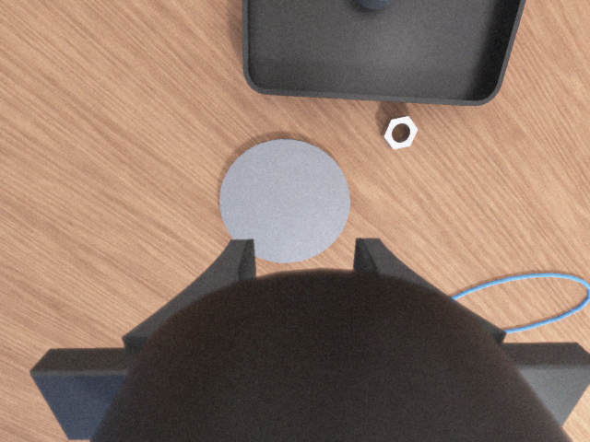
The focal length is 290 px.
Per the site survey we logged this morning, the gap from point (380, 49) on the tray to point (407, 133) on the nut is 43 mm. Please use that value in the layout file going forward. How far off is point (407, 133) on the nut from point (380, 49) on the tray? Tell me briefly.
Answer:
43 mm
